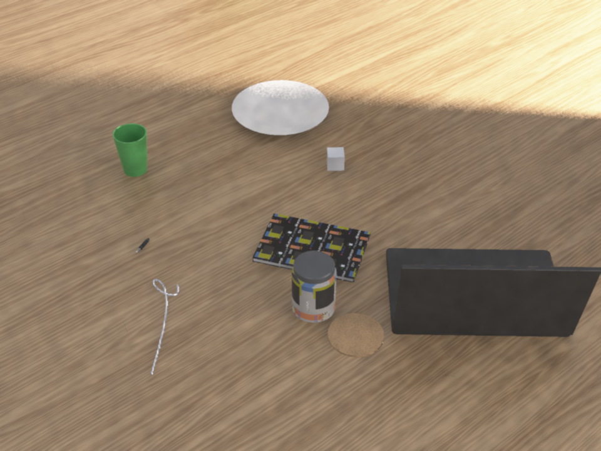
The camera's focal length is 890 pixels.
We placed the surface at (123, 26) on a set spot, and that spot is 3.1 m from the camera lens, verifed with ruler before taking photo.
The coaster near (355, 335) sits 2.03 m from the camera.
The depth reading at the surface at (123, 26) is 3.1 m.
